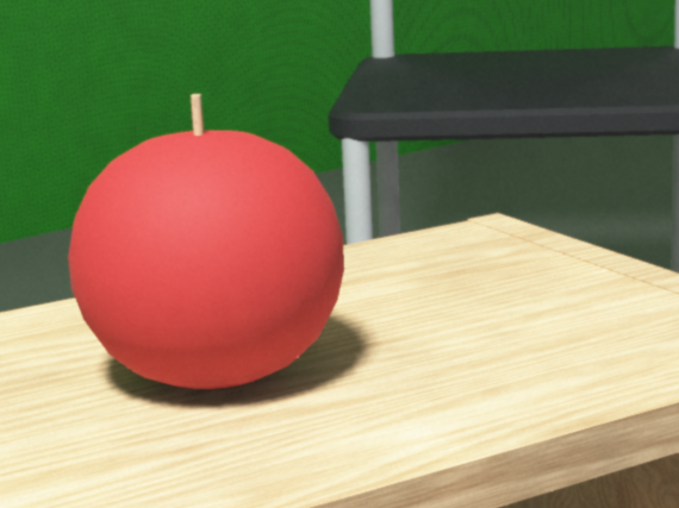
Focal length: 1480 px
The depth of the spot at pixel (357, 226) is 156cm.
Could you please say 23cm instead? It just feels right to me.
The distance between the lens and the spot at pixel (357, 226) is 156cm.
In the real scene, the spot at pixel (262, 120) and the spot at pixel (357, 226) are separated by 169cm, point to point.
